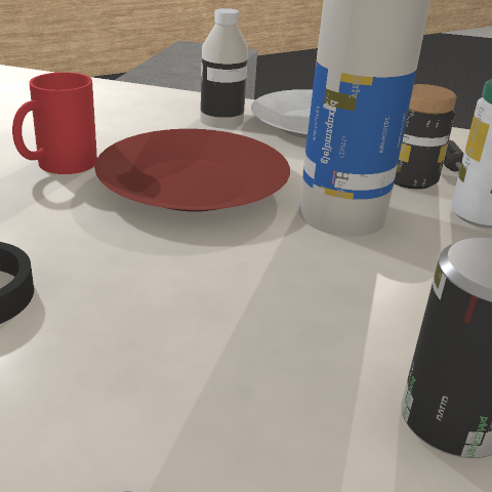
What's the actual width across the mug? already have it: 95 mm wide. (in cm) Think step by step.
Actual size ≈ 9.5 cm (as stated)
There's nothing to calculate: the width is 9.5 cm.
